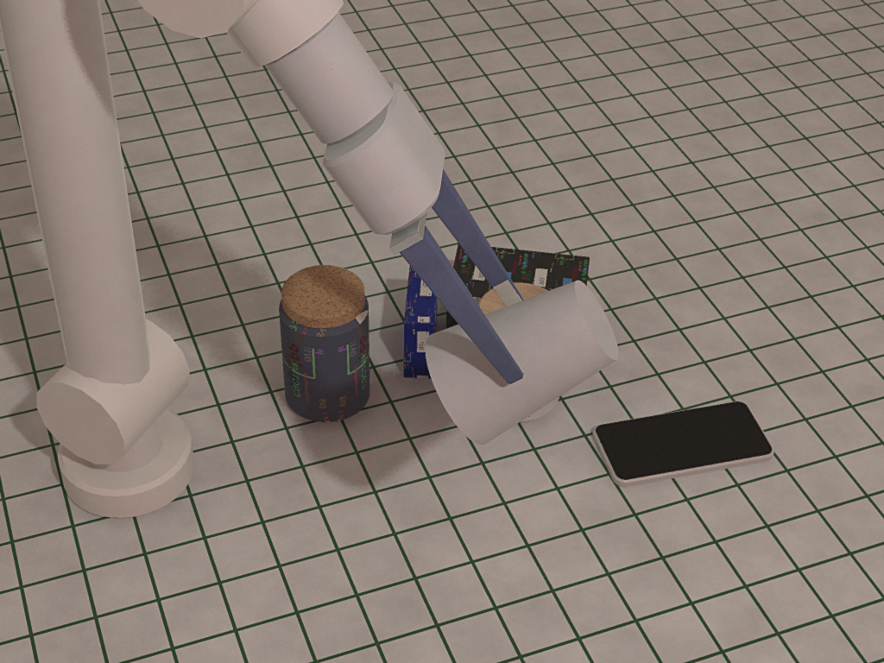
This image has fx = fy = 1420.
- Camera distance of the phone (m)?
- approximately 1.275m
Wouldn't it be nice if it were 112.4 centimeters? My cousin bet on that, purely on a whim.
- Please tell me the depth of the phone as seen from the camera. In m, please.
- approximately 1.275m
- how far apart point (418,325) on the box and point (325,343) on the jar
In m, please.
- approximately 0.109m
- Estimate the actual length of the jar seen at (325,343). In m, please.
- approximately 0.142m
